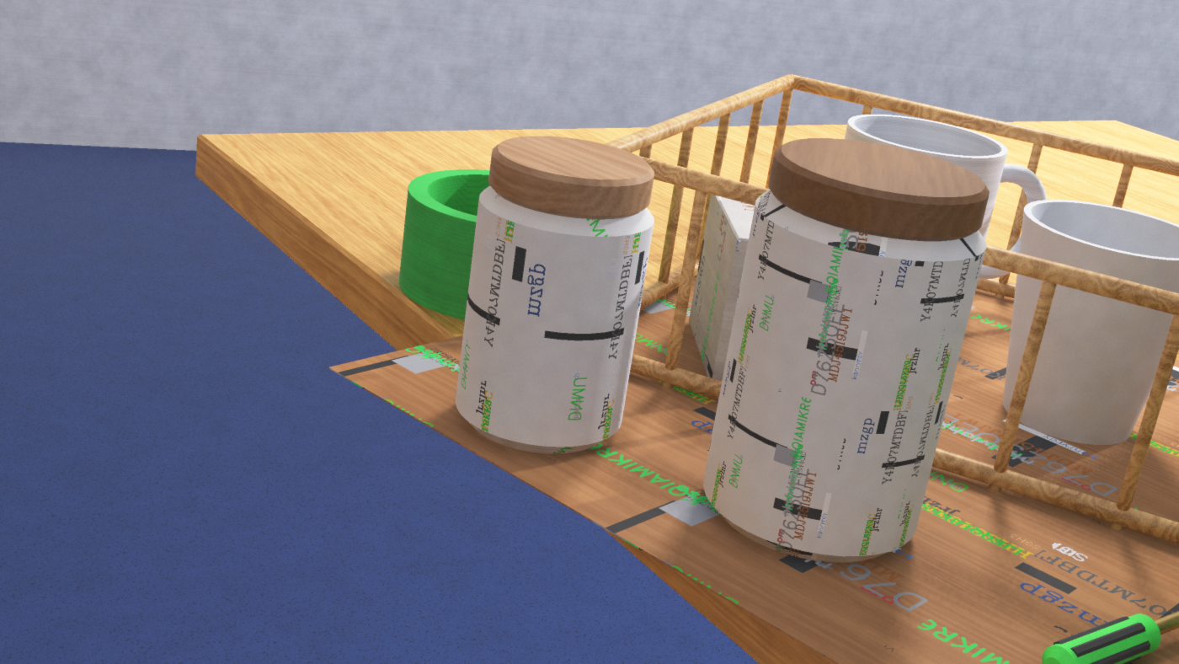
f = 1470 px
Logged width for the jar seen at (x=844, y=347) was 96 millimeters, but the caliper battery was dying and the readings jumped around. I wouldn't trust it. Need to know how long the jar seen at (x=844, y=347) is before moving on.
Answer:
148 millimeters.
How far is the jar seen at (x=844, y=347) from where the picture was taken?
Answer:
483 millimeters.
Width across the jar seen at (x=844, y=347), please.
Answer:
77 millimeters.
